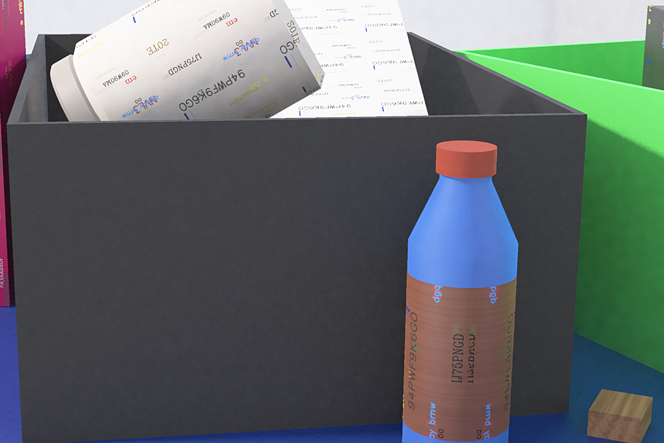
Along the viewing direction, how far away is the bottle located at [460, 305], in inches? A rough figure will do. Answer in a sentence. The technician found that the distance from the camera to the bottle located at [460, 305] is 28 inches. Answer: The distance from the camera to the bottle located at [460, 305] is 28 inches.
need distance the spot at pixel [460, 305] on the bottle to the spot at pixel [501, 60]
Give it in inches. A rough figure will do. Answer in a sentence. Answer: The segment joining the spot at pixel [460, 305] on the bottle and the spot at pixel [501, 60] has a length of 14 inches.
